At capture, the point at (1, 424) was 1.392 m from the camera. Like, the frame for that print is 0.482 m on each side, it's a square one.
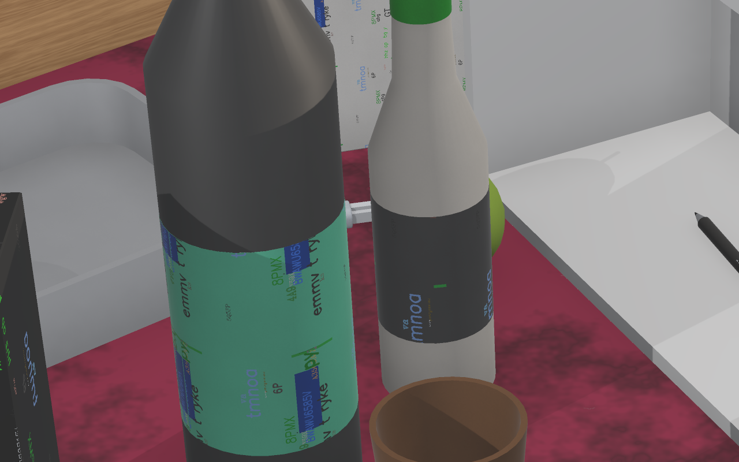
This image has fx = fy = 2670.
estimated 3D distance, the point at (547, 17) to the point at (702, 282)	0.227 m.
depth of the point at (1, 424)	1.392 m.
